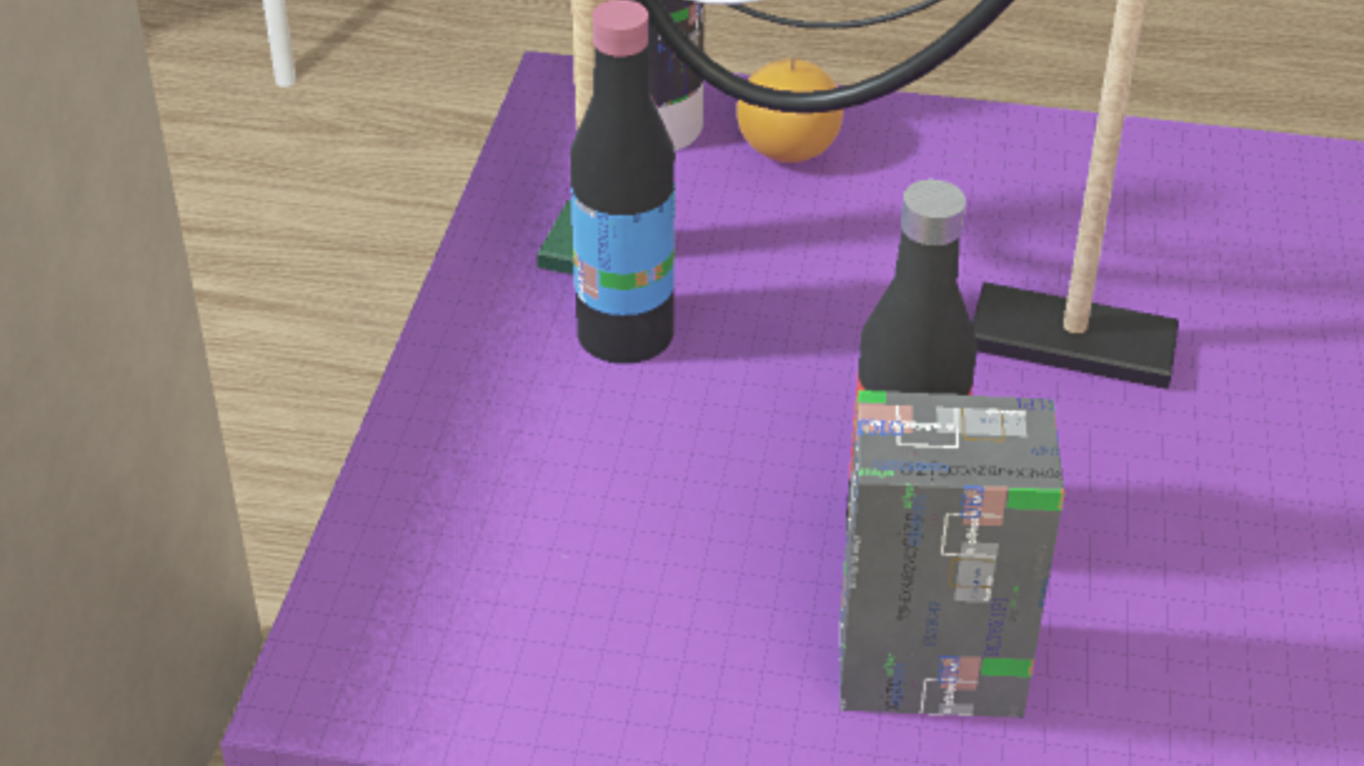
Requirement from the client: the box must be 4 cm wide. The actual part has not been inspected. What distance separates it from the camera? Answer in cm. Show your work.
Physical span ≈ 9.6 cm
Edges: (848, 549), (1053, 560)
Span in pixels = sqrt((1053 - 848)^2 + (560 - 549)^2) = 205 px
Focal length ≈ 1920 px
Distance = focal length * physical span / span in pixels = 1920 * 9.6 / 205 = 89.9 cm
